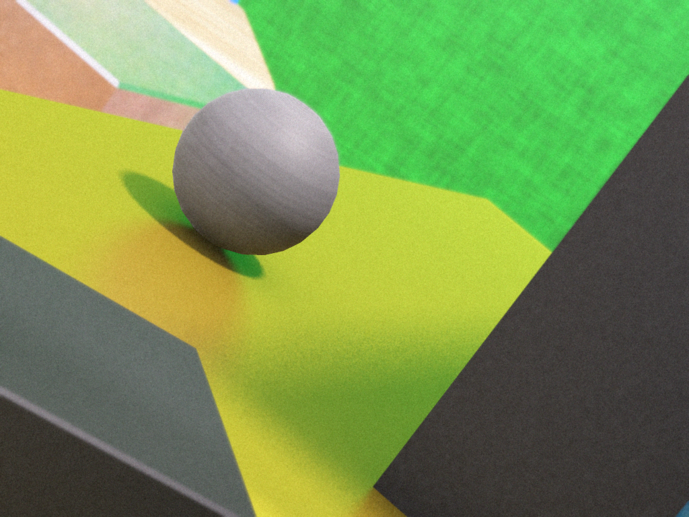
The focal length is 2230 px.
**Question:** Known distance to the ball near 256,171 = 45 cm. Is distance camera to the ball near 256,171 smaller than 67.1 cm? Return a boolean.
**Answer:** true

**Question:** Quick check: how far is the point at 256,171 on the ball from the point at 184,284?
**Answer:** 3.4 cm

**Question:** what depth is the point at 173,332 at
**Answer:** The depth is 39.8 cm.

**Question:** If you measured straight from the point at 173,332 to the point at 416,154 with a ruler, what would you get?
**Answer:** 257 cm

